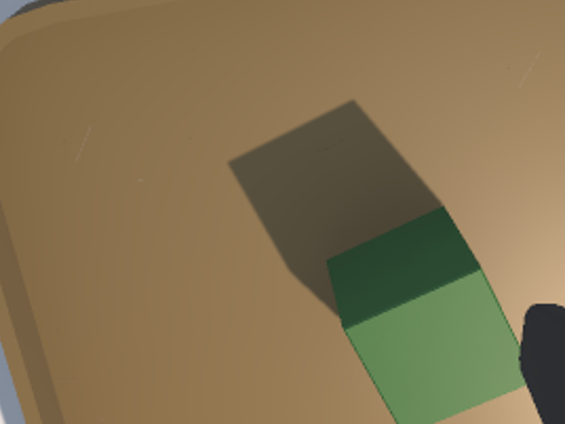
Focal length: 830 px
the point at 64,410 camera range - 27 cm
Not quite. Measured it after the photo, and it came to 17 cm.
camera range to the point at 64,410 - 17 cm
